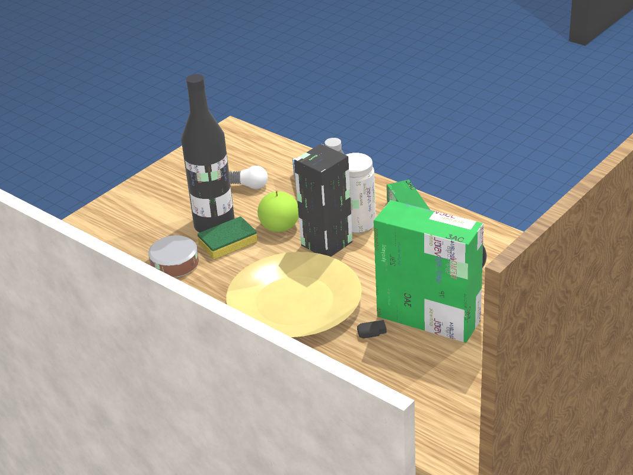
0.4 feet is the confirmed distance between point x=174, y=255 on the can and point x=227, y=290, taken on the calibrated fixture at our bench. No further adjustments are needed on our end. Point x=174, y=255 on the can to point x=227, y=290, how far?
The answer is 0.4 feet.
